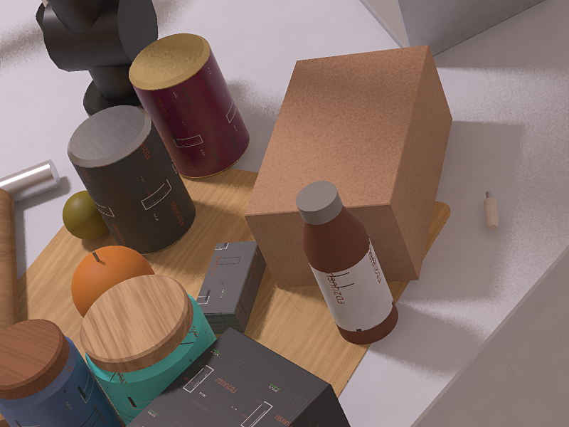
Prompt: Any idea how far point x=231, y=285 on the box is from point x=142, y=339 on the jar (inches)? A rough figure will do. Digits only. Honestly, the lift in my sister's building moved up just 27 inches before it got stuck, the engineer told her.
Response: 5

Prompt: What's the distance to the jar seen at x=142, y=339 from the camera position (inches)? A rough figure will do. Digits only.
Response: 38

